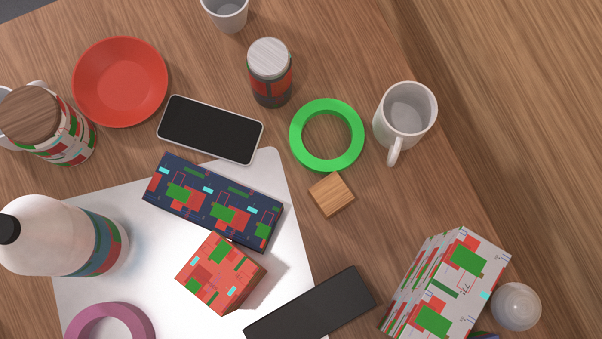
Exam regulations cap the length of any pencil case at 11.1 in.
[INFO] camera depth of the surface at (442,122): 46.1 in
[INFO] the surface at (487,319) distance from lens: 35.1 in
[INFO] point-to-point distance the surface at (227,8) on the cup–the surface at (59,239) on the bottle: 18.5 in
